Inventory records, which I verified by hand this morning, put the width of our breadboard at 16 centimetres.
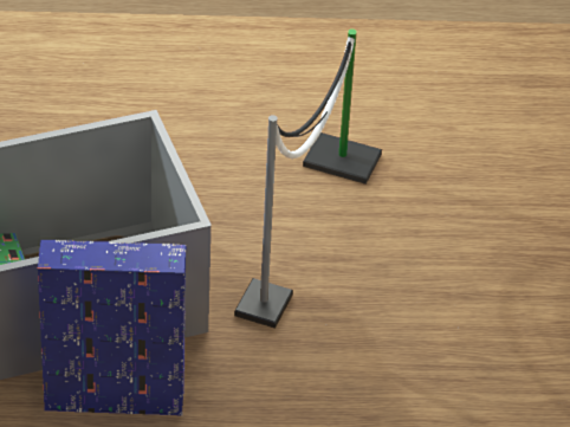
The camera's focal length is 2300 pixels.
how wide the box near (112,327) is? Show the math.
Distance ≈ 316.3 cm
Edges: (40, 326), (184, 328)
Size in the image = √((184 − 40)² + (328 − 326)²) = 144 px
Physical size = distance × size in the image ÷ focal length = 316.3 × 144 ÷ 2300 = 19.8 cm
